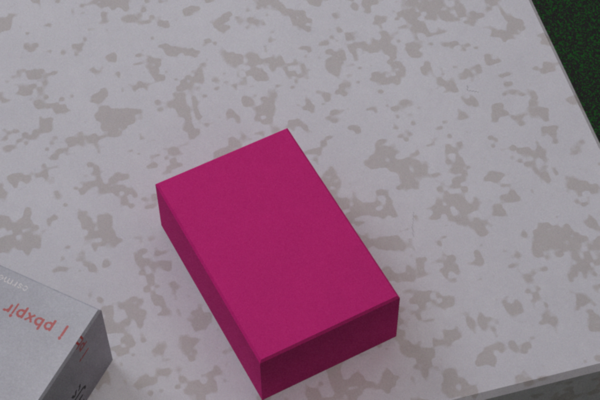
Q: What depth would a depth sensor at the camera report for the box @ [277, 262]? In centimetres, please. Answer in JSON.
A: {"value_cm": 51.3}
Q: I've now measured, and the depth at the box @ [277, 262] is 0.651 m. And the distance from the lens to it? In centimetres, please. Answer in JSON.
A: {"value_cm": 65.1}
